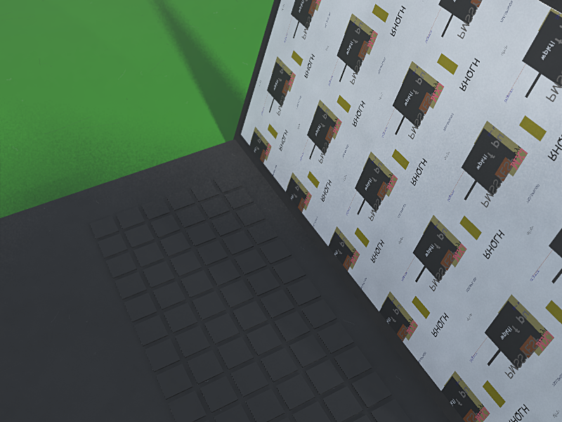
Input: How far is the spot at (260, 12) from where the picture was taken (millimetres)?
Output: Approximately 657 millimeters
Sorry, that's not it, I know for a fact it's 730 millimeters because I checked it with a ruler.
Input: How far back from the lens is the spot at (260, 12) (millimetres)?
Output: 730 millimeters
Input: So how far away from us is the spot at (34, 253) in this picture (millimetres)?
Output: Approximately 451 millimeters
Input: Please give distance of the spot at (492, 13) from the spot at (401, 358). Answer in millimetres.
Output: Approximately 214 millimeters
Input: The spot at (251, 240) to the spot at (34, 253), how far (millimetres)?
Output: Approximately 162 millimeters
